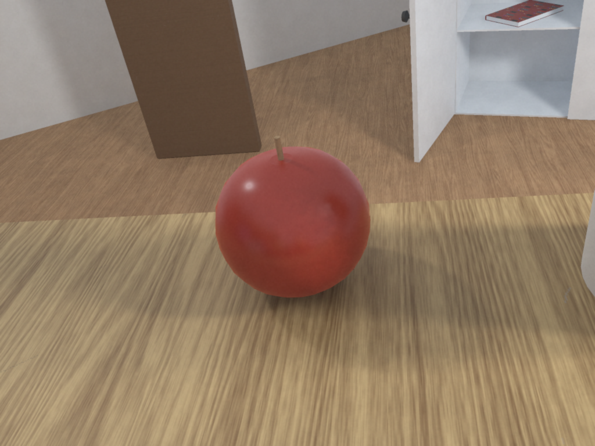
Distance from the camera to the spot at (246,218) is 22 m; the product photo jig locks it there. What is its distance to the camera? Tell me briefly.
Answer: Roughly 22.1cm. The 22 m figure must have the wrong number or unit.
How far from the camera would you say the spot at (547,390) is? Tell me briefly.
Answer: Close to 19.7cm.
